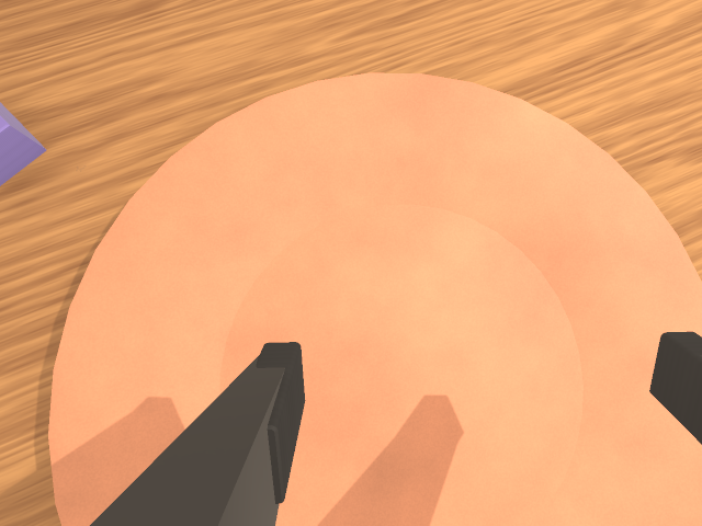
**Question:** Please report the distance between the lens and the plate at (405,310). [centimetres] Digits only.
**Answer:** 18.7

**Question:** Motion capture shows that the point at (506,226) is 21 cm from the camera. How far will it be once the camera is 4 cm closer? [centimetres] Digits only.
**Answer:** 17

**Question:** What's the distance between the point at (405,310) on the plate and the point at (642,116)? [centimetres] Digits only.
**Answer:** 16.2

